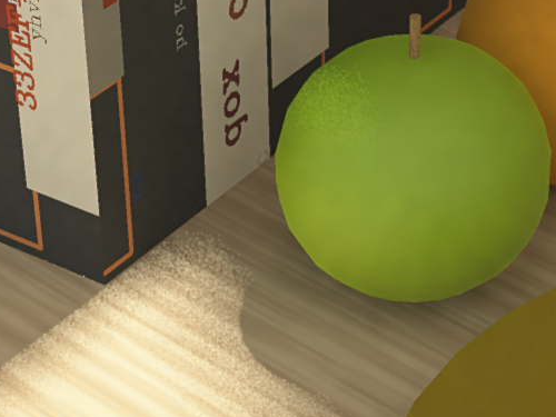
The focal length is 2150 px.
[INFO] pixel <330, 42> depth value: 56.1 cm
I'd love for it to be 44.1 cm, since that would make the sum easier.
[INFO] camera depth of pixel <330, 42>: 56.1 cm
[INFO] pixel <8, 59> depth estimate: 48.9 cm
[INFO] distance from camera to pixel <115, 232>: 50.4 cm
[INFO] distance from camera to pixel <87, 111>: 48.2 cm
